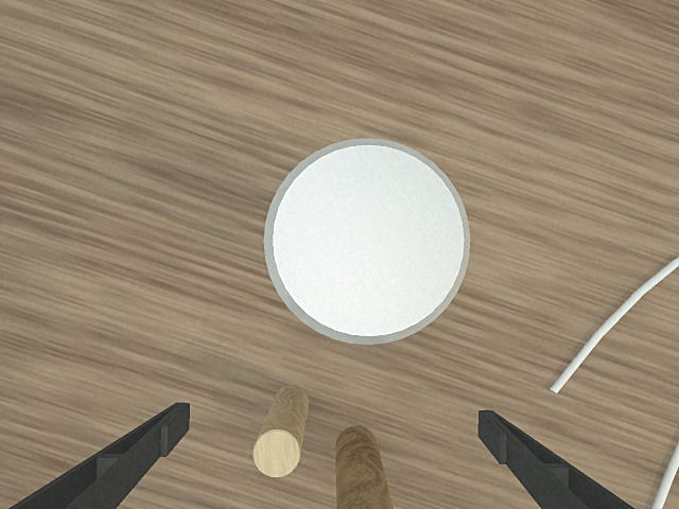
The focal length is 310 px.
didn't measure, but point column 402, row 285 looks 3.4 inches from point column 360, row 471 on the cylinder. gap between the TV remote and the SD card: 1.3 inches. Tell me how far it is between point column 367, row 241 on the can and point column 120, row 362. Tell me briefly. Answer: My estimate is 8.1 inches.
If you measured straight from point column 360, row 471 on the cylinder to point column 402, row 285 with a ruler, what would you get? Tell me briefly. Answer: Around 4.8 inches.
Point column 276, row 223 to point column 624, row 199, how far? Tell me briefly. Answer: I get 10.1 inches.
